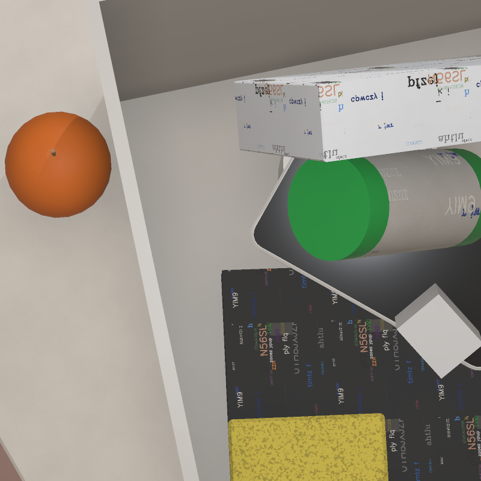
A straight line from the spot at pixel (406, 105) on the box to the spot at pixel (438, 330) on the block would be 0.149 m long.
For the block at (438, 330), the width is 0.042 m.
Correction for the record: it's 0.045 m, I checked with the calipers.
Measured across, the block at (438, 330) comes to 0.045 m.
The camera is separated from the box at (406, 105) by 0.743 m.
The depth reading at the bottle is 0.769 m.
